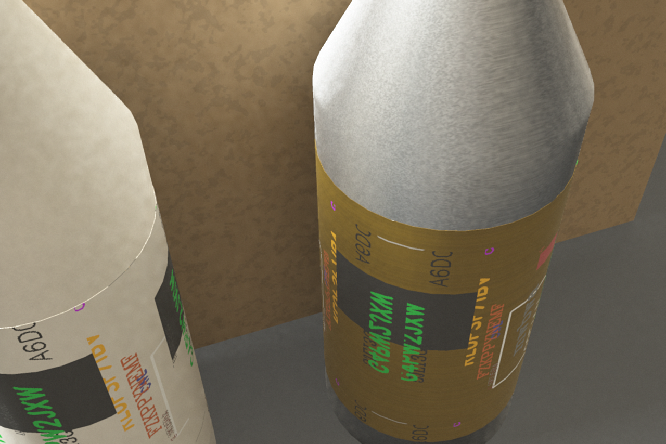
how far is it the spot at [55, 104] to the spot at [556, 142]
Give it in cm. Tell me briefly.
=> The Euclidean distance from the spot at [55, 104] to the spot at [556, 142] measures 10.3 cm.
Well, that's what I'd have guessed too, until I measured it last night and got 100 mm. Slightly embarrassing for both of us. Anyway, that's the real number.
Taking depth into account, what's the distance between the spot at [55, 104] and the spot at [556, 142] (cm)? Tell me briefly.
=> Measured in 3D, the distance from the spot at [55, 104] to the spot at [556, 142] is 10 cm.
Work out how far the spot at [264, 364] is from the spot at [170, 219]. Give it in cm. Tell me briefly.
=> A string stretched from the spot at [264, 364] to the spot at [170, 219] would measure 7.1 cm.
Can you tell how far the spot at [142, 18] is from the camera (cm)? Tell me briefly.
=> The depth of the spot at [142, 18] is 19.4 cm.
